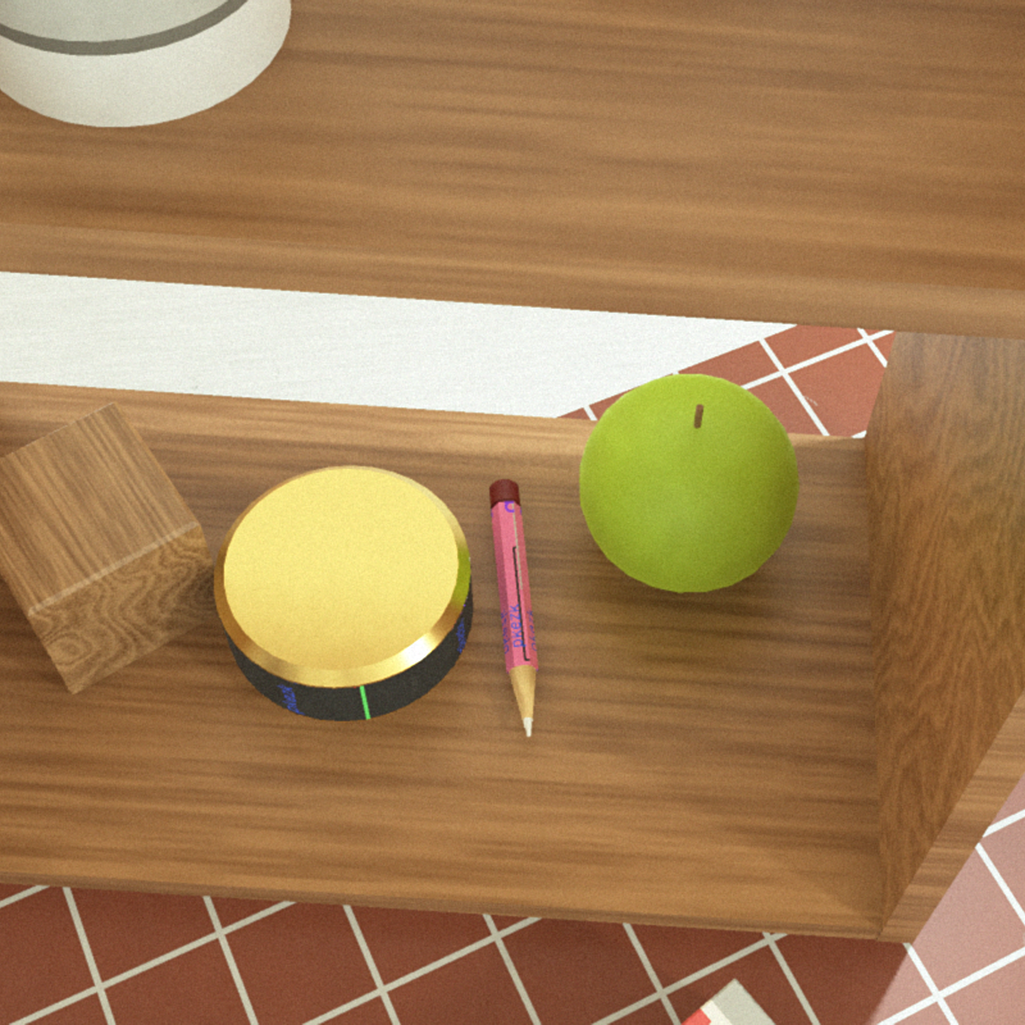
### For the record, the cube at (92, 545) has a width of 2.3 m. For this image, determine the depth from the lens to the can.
20.8 in

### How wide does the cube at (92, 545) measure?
It looks closer to 2.3 in, so I'd double-check that 2.3 m.

